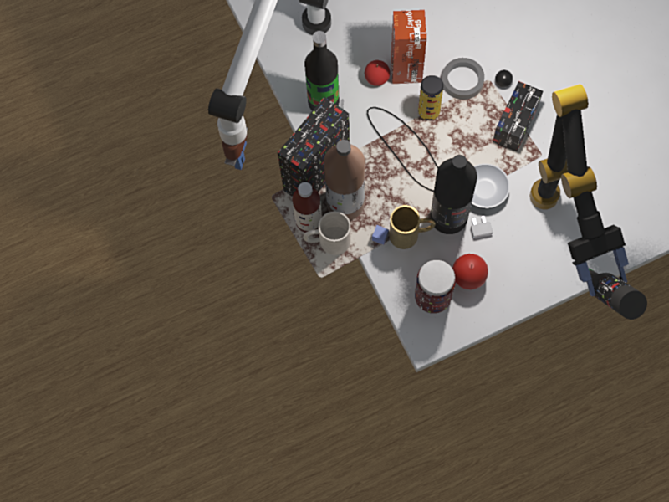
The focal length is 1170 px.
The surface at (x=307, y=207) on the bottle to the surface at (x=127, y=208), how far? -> 128 centimeters
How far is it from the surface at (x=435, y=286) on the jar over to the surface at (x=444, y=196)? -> 19 centimeters
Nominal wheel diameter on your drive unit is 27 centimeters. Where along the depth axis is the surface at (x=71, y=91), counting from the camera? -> 385 centimeters
